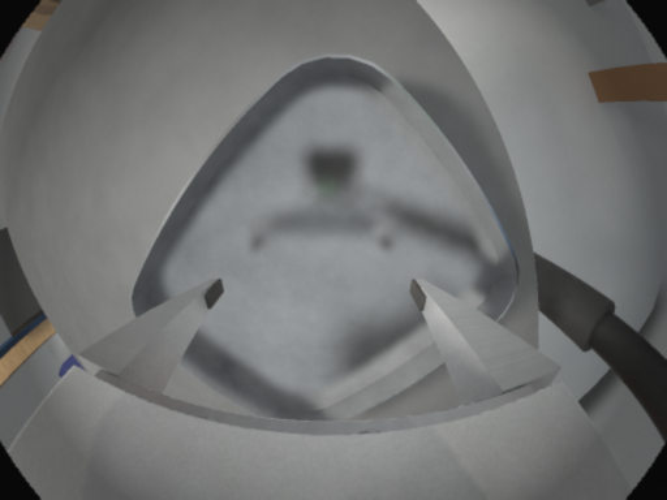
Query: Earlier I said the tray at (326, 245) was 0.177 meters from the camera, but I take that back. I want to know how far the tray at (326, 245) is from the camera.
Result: Close to 0.15 meters.
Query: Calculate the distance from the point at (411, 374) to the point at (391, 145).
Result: Close to 0.172 meters.
